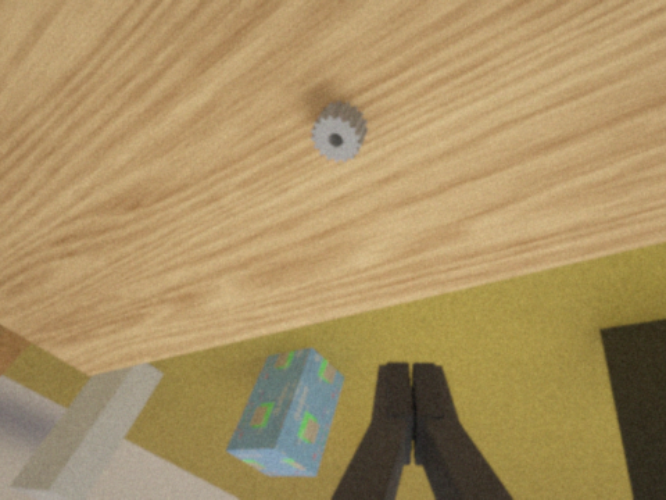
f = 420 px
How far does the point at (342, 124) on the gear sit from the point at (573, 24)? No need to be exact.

I get 12 centimeters.

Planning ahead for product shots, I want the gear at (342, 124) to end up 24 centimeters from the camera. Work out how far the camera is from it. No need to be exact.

Estimated at 23 centimeters.

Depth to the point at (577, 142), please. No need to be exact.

Maybe 22 centimeters.

